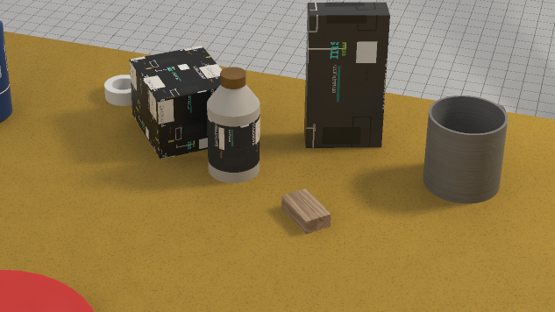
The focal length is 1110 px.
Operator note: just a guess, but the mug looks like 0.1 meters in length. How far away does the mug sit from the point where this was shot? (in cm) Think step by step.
True span ~ 12.8 cm
Opposite edges: (460, 203), (470, 95)
Span in the image = sqrt((470 - 460)**2 + (203 - 95)**2) = 108 px
Depth = focal length * true span / span in the image = 1110 * 12.8 / 108 = 131.6 cm
